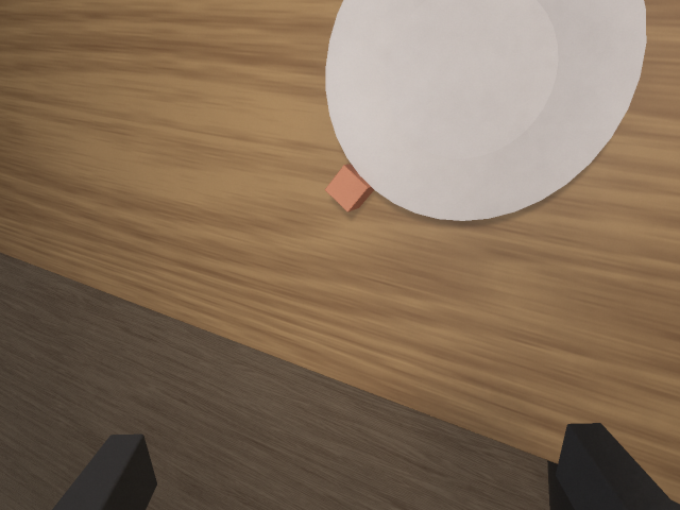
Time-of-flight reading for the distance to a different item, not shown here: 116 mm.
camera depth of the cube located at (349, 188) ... 317 mm
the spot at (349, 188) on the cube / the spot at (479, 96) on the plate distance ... 111 mm
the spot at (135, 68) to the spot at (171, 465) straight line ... 1942 mm
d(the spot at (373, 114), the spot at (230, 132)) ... 142 mm
